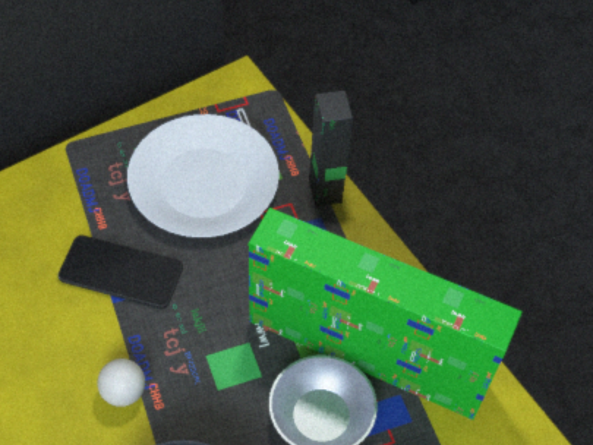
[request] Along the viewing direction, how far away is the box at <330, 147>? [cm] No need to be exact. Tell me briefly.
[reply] 129 centimetres from the camera.
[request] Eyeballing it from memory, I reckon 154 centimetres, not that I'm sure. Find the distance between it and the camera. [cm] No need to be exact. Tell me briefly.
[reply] Depth: 129 centimetres.
